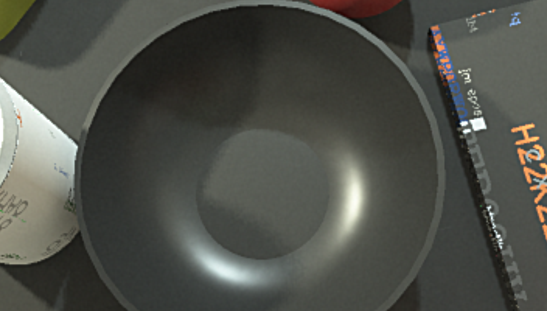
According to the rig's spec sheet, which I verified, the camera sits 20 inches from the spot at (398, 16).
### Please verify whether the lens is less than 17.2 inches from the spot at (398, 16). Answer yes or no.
no

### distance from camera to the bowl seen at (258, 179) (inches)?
18.9

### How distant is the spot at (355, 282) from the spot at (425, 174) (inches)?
2.9

